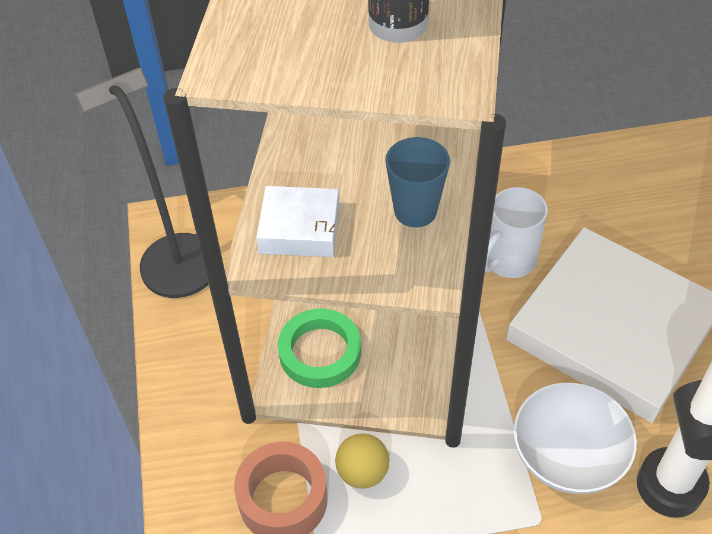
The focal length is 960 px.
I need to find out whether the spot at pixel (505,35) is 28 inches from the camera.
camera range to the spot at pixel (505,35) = 124 inches
